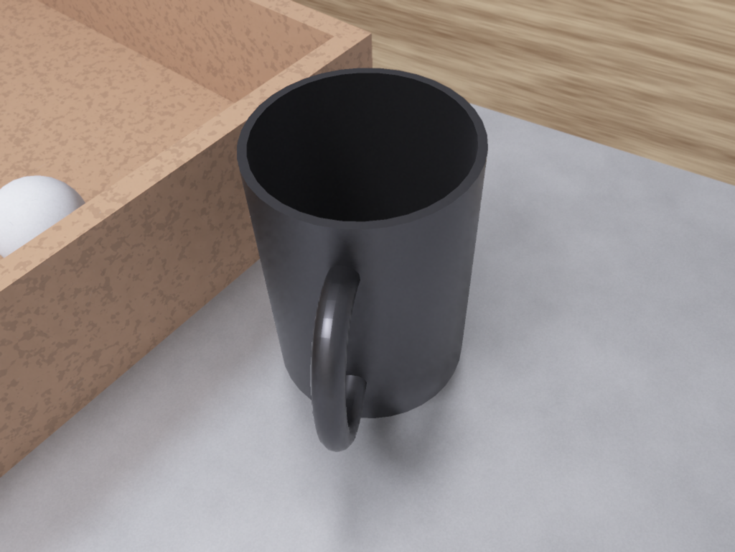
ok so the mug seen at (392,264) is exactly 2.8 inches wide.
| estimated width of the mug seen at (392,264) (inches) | 2.8 |
